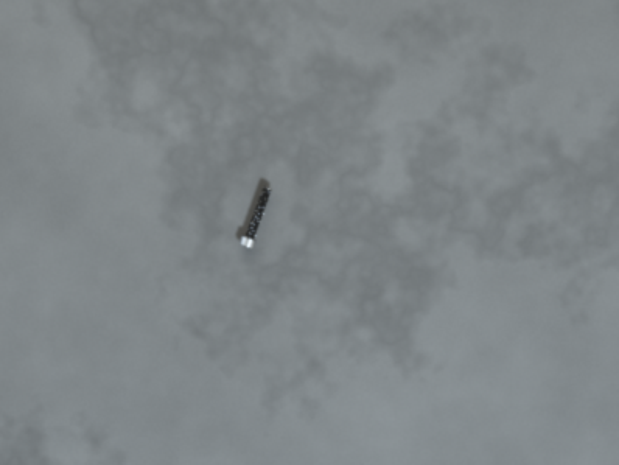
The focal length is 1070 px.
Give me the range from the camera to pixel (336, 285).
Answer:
41 centimetres
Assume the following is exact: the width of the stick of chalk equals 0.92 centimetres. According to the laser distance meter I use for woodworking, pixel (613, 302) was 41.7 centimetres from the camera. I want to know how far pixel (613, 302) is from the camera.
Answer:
41.7 centimetres
